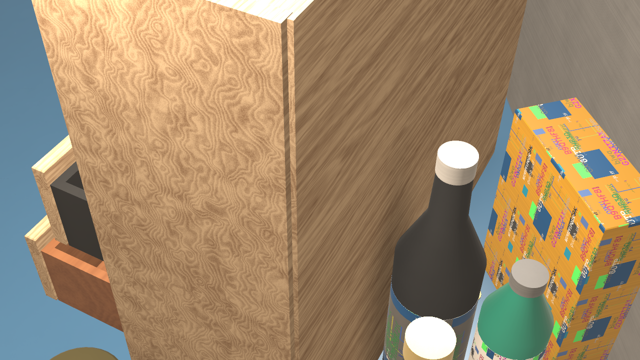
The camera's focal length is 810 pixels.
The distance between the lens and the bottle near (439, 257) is 25 inches.
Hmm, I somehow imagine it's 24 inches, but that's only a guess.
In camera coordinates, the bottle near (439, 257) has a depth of 25 inches.
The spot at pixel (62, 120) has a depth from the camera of 42 inches.
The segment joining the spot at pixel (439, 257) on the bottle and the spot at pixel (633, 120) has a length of 28 inches.
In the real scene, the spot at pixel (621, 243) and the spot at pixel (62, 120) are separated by 29 inches, point to point.
